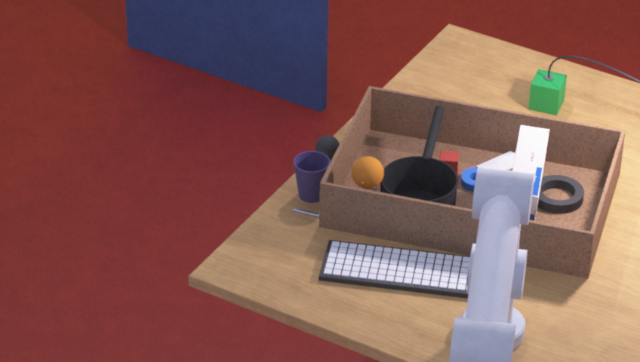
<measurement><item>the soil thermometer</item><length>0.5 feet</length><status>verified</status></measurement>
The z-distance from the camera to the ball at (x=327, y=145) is 15 feet.
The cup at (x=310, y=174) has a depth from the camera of 14.5 feet.
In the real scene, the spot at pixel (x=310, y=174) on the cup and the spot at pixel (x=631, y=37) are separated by 7.9 feet, point to point.
